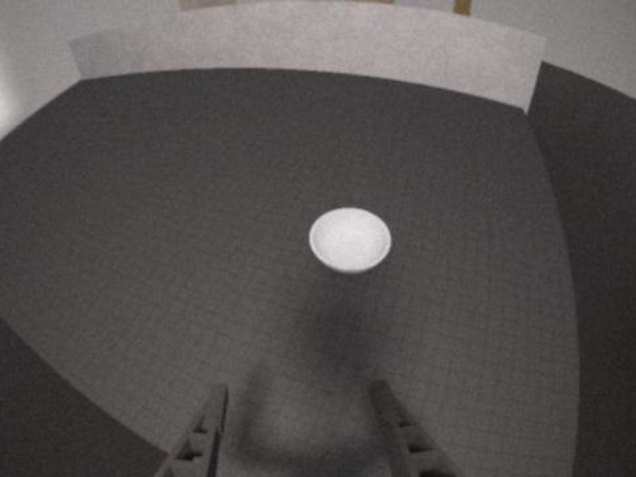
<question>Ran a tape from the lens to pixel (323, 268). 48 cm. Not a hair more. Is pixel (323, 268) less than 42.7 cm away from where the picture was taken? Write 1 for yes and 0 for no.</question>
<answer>0</answer>
